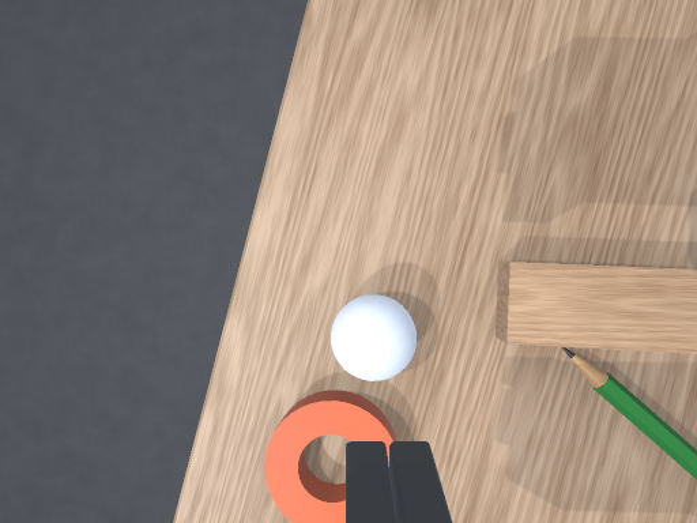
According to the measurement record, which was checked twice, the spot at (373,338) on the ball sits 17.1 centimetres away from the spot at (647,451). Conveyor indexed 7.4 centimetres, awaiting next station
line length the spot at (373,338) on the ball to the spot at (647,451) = 17.1 centimetres
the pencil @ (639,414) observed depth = 25.2 centimetres
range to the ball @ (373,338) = 22.8 centimetres
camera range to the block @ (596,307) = 24 centimetres
